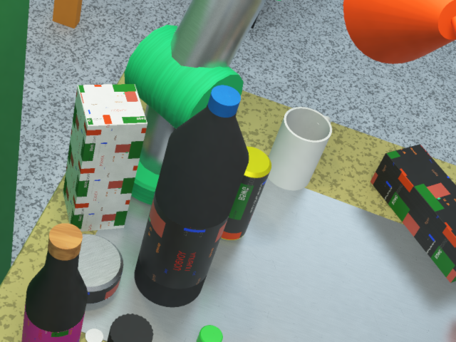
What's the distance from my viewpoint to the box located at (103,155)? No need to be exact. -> 92 cm.
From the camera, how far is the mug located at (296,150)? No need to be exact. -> 110 cm.
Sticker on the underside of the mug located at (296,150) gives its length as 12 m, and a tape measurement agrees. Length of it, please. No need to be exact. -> 12 m can't be right. It looks like about 12 cm.
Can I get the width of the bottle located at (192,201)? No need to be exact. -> 8 cm.
